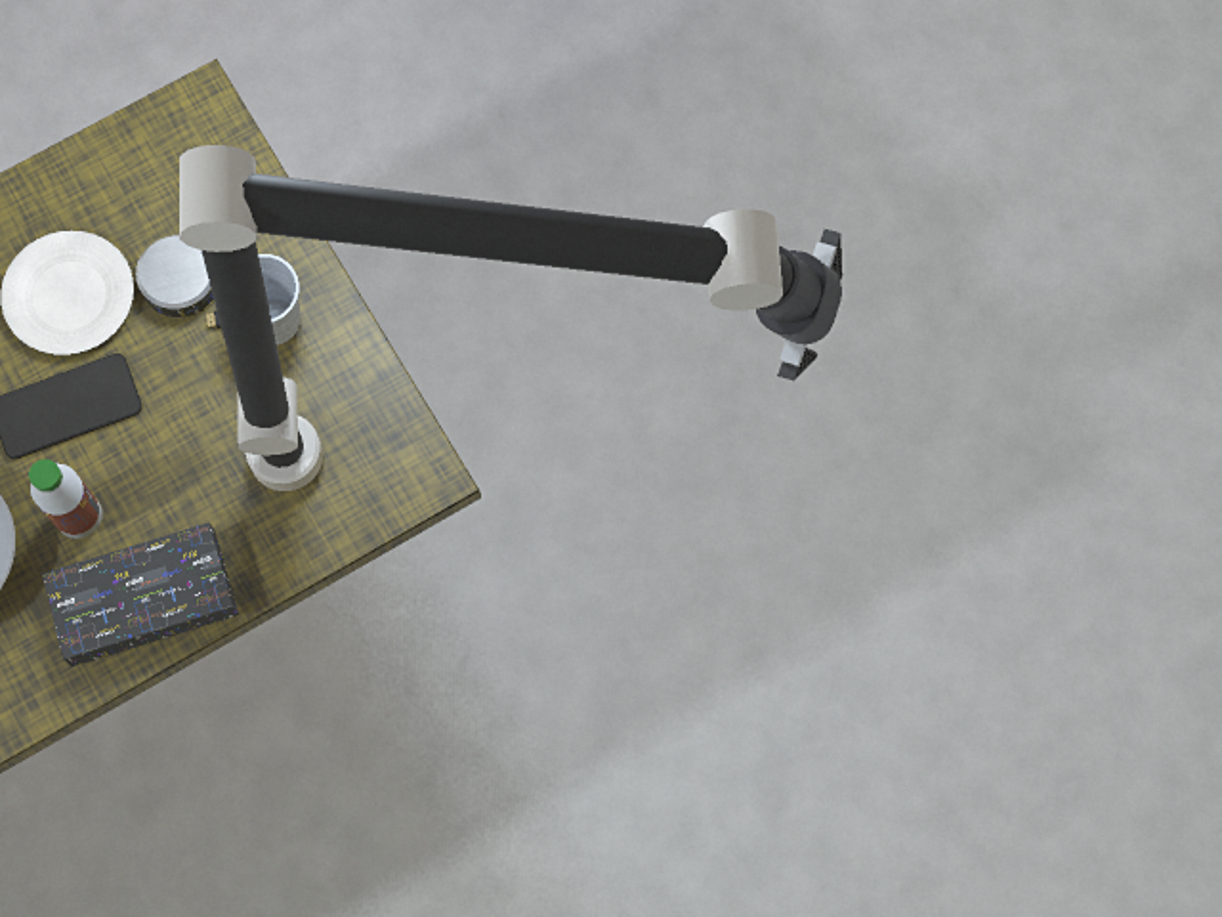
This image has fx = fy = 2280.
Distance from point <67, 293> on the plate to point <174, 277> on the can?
approx. 0.4 feet
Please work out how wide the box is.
approx. 0.3 feet
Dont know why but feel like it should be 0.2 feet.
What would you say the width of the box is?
approx. 0.3 feet
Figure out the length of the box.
approx. 0.6 feet
